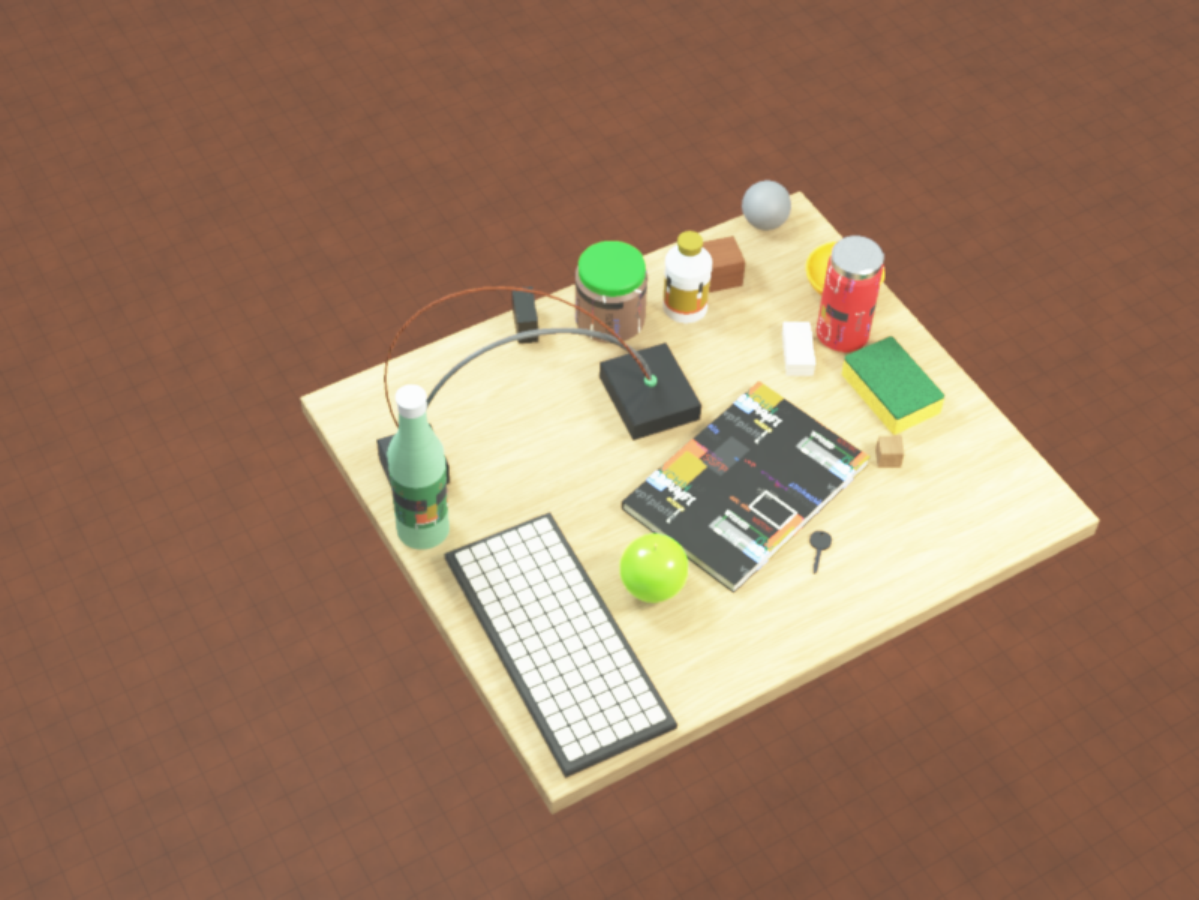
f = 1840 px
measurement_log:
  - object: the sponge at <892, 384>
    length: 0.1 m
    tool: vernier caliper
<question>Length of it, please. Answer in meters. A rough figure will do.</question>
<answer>The overall length of the sponge at <892, 384> works out to 0.1 m.</answer>
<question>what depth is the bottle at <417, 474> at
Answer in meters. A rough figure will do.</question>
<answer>The distance between the lens and the bottle at <417, 474> is 1.7 m.</answer>
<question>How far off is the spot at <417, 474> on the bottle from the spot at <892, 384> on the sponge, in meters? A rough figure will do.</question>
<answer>The straight-line distance between the spot at <892, 384> on the sponge and the spot at <417, 474> on the bottle is 0.5 m.</answer>
